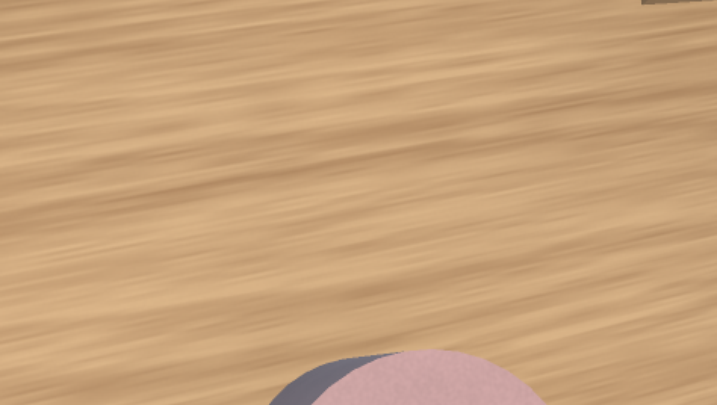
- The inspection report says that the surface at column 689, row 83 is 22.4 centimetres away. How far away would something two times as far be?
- 44.8 centimetres
